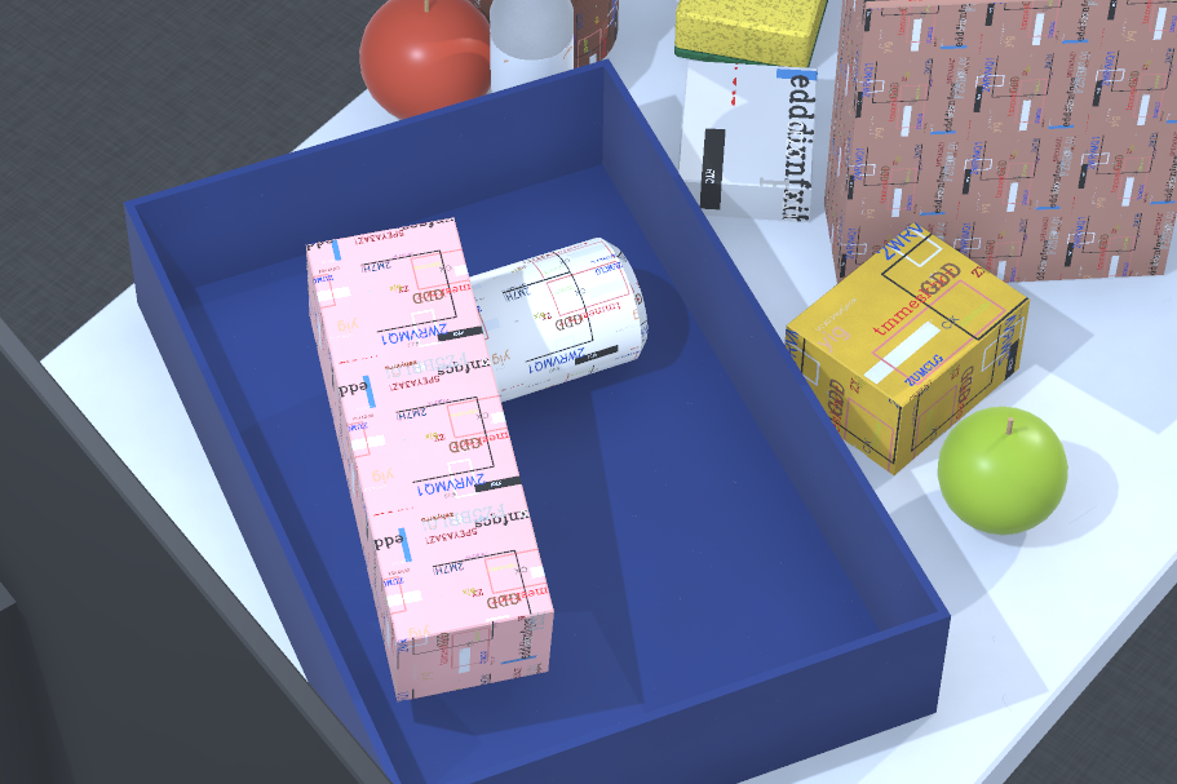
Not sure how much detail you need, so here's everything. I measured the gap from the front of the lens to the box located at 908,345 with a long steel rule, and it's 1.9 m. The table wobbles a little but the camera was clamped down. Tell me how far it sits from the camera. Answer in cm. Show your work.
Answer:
Distance = 190.0 cm (as stated)
Answer: 190.0 cm
